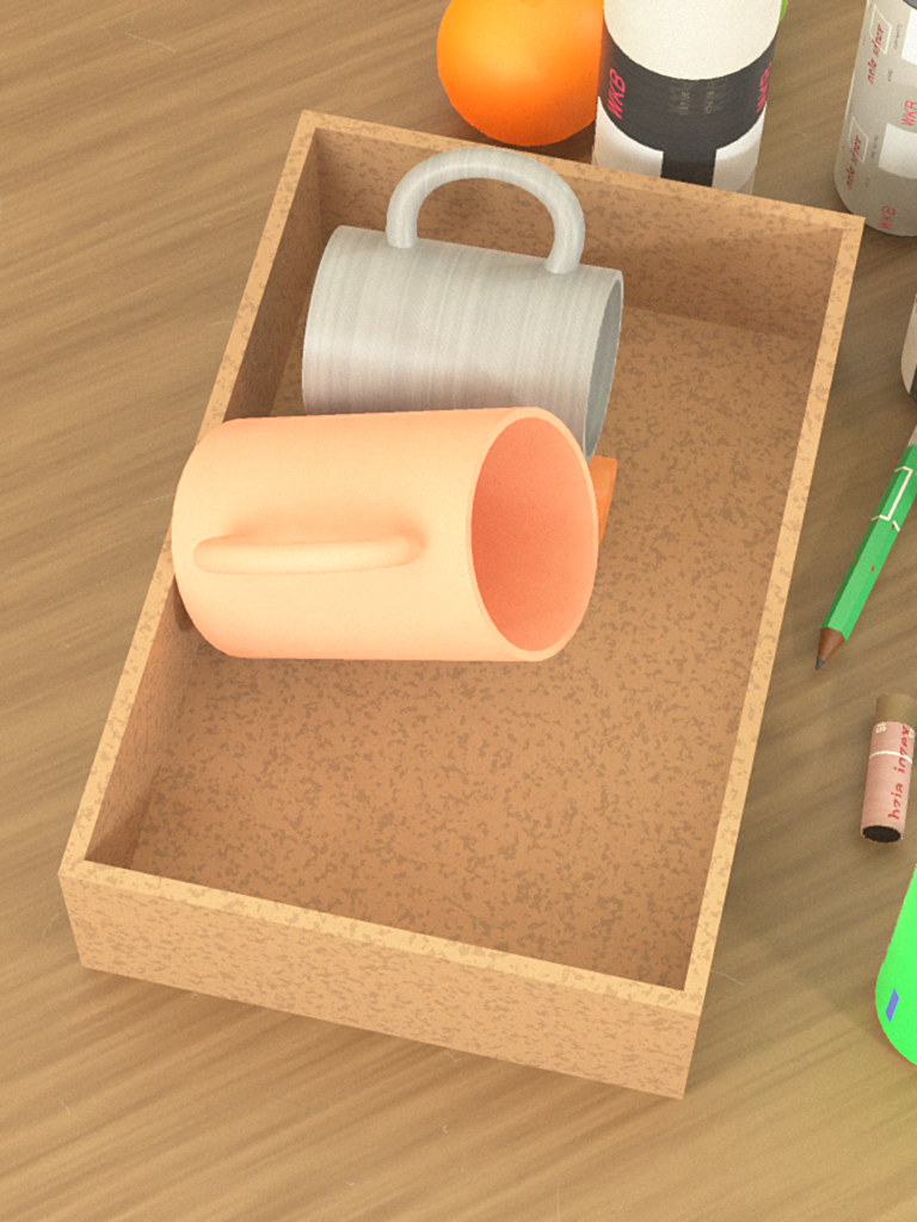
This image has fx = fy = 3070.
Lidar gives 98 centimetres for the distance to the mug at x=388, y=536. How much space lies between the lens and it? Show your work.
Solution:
Depth ≈ 98.0 cm, as given
So the depth is 98.0 cm.
